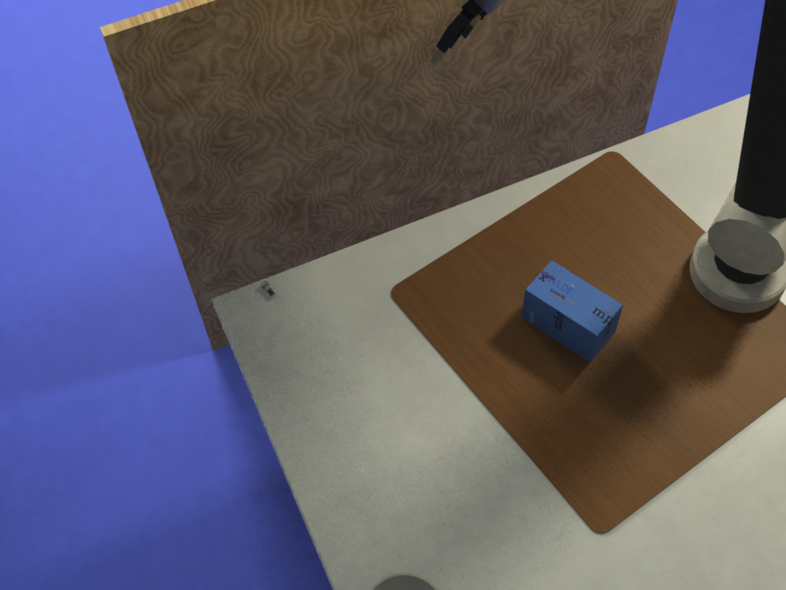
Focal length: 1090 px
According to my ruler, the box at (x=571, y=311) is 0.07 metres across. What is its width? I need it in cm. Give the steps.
Actual span = 7.0 cm (from the question)
No estimate is needed, so the answer is 7.0 cm.
